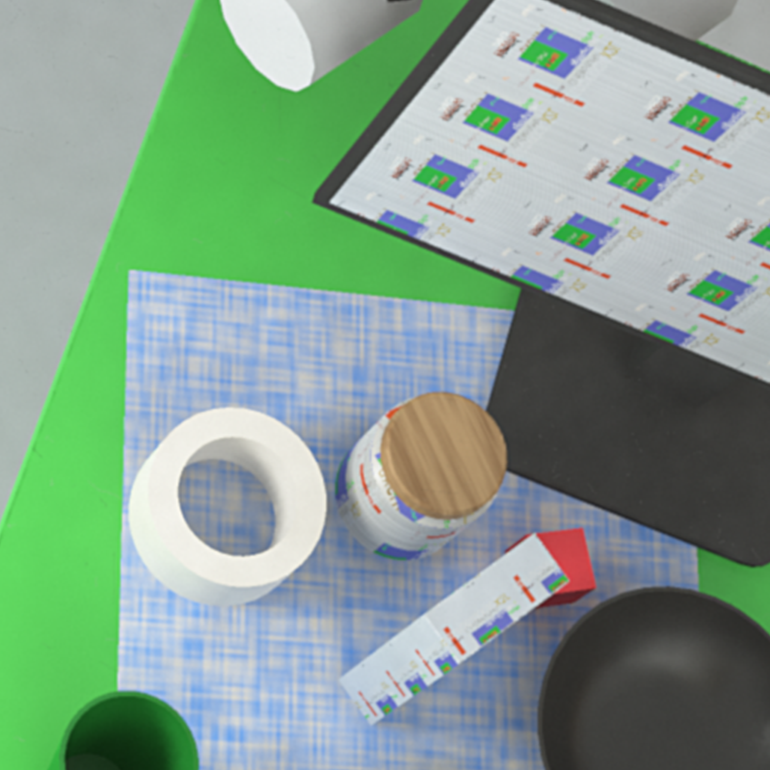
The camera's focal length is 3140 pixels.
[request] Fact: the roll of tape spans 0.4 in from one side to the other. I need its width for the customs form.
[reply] I think there's been a mix-up: it looks like 0.4ft, not 0.4 in.
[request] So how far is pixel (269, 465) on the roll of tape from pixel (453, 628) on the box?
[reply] Approx. 0.7ft.
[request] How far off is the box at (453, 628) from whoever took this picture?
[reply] Approx. 5.9ft.
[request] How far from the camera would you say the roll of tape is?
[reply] Approx. 6.4ft.
